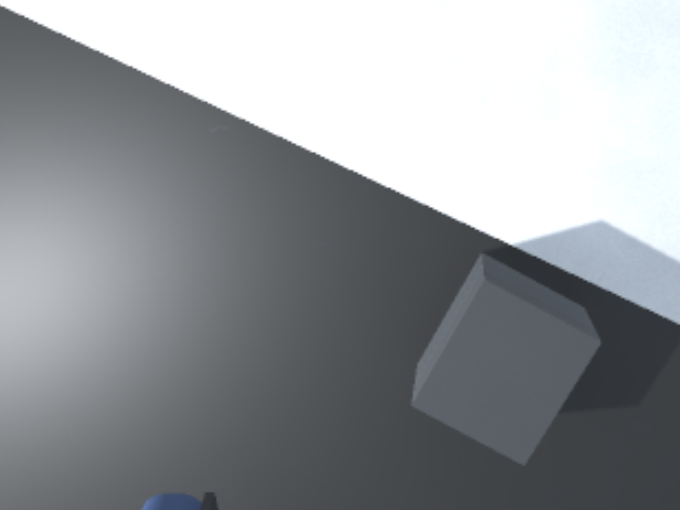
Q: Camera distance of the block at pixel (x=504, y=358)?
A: ~193mm
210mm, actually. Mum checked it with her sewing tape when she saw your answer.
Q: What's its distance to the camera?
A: 210mm
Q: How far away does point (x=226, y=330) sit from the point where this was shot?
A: ~255mm
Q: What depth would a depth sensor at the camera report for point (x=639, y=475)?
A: ~244mm
